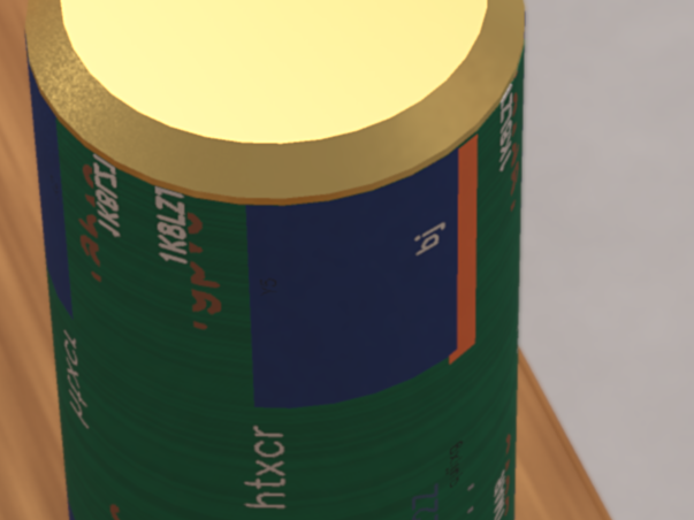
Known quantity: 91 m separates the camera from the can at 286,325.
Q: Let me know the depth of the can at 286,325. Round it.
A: 91 m can't be right. It looks like about 0.49 m.
